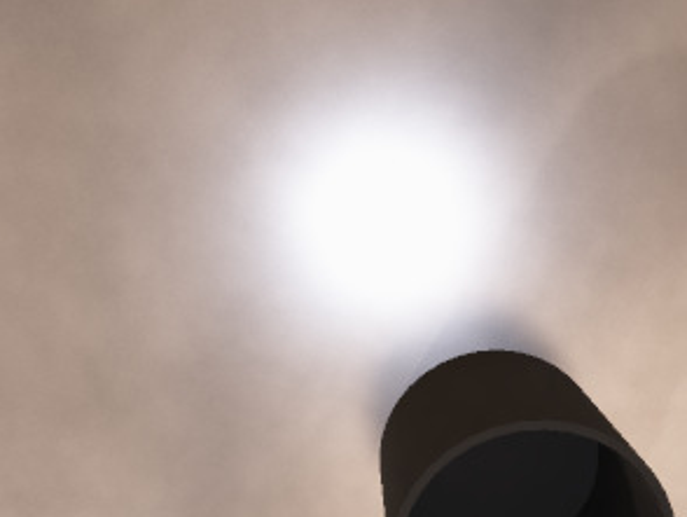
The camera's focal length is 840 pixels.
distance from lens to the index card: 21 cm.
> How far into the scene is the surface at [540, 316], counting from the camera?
The distance between the lens and the surface at [540, 316] is 31.8 cm.
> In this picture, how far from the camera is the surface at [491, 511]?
The range from the camera to the surface at [491, 511] is 32.7 cm.
